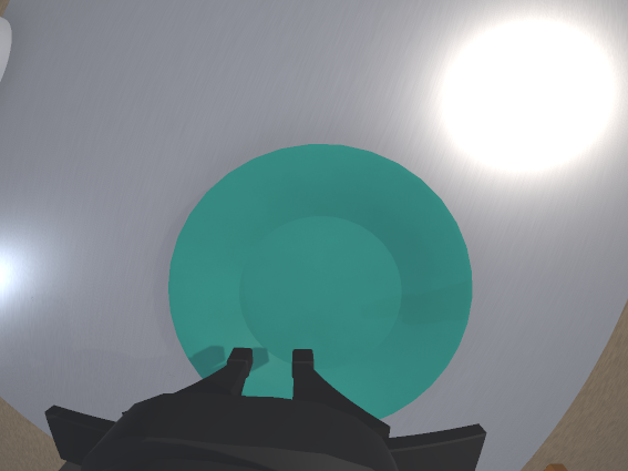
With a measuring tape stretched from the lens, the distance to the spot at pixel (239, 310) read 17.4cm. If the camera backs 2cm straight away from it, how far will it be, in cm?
19.4cm.
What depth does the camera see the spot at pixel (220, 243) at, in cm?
16.1cm.
